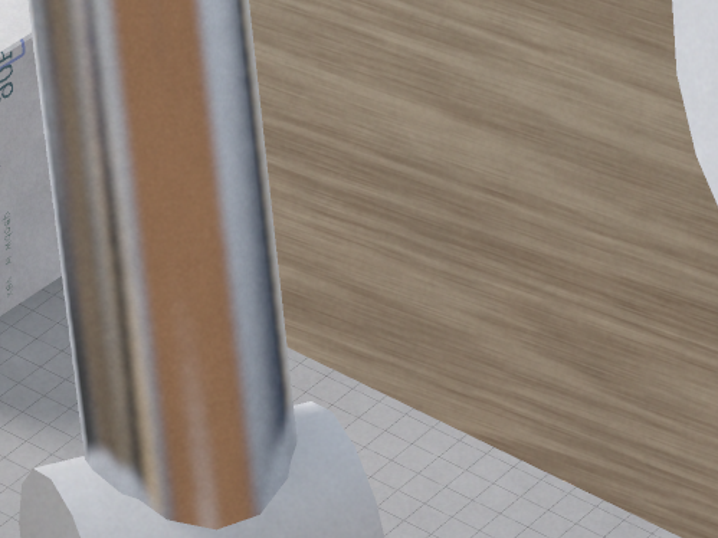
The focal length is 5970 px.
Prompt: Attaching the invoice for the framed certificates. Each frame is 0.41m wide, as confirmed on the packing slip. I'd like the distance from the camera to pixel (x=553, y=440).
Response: Maybe 1.93m.

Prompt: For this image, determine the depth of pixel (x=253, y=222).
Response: Estimated at 1.3m.

